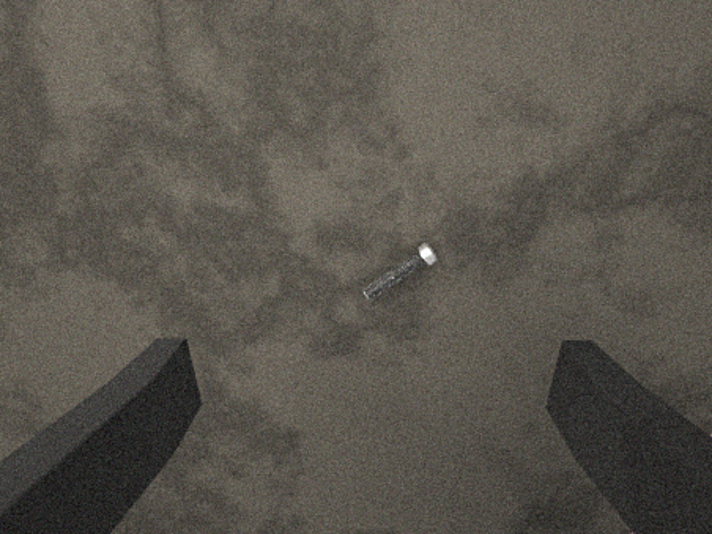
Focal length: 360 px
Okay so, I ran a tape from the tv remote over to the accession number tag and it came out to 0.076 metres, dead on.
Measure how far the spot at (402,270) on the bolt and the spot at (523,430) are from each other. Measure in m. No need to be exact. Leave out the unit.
0.16
